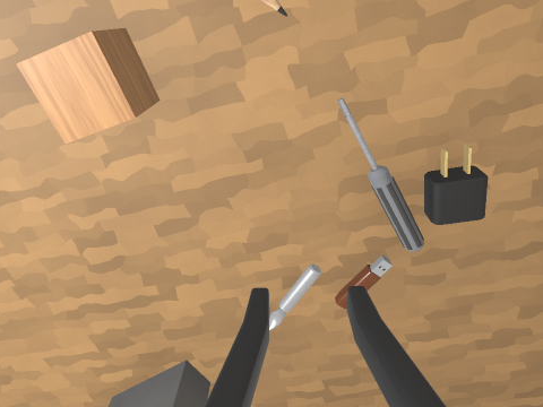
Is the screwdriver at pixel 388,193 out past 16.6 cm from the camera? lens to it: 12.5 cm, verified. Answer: no
